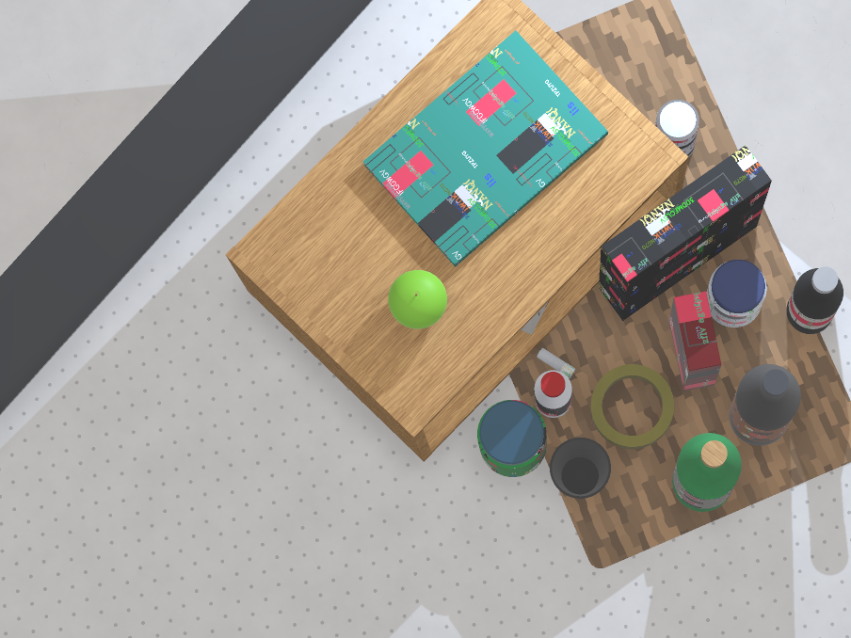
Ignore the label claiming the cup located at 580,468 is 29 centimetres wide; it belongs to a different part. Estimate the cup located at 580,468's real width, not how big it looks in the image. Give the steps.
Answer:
Depth ≈ 369.7 cm
Edges: (550, 468), (610, 468)
Span in pixels = 610 − 550 = 60 px
Focal length ≈ 2990 px
Actual span = depth × span in pixels ÷ focal length = 369.7 × 60 ÷ 2990 = 7.4 cm
